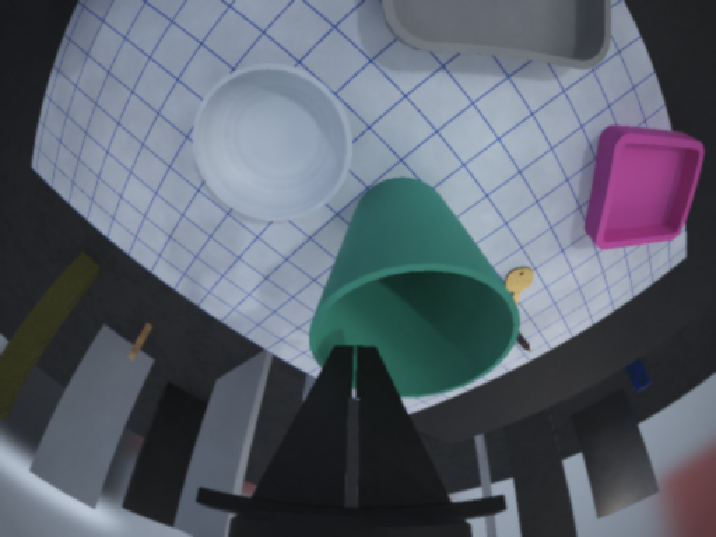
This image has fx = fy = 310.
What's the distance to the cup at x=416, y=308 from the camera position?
7.6 inches
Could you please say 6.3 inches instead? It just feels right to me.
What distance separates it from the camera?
7.6 inches
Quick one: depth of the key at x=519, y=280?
9.3 inches
